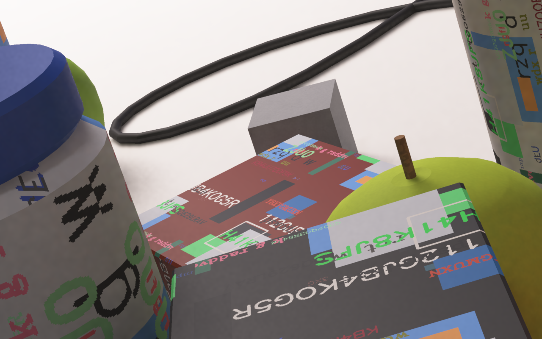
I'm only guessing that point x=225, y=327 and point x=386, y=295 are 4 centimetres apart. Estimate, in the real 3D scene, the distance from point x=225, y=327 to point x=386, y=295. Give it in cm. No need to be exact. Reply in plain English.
A straight line from point x=225, y=327 to point x=386, y=295 would be 3 centimetres long.
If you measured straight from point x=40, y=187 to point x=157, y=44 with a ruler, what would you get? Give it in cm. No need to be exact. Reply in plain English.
Between point x=40, y=187 and point x=157, y=44, the distance is 47 centimetres.
